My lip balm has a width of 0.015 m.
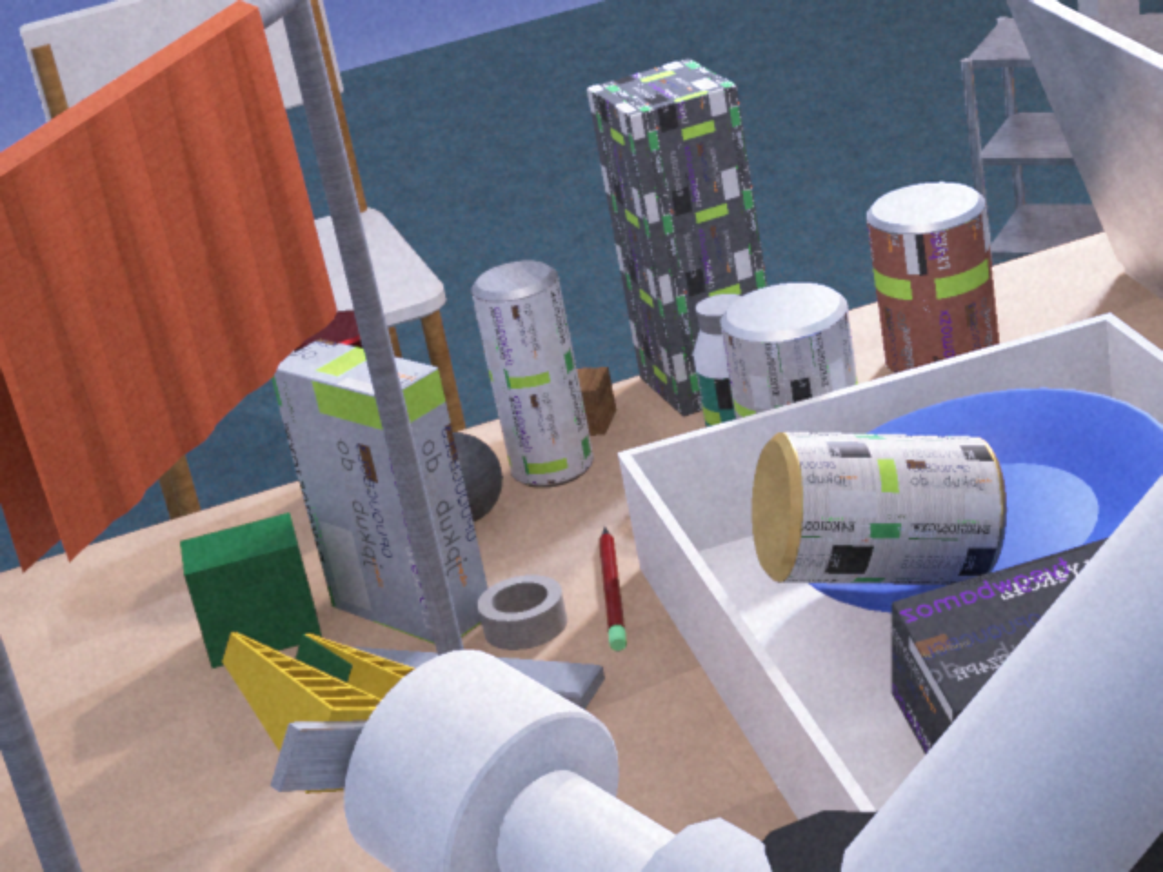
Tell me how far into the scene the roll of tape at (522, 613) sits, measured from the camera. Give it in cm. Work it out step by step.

True span ≈ 4.6 cm
Edge pixels: (482, 620), (564, 604)
Span in pixels = sqrt((564 - 482)^2 + (620 - 604)^2) = 84 px
Focal length ≈ 2230 px
Distance from the camera = focal length * true span / span in pixels = 2230 * 4.6 / 84 = 122.1 cm
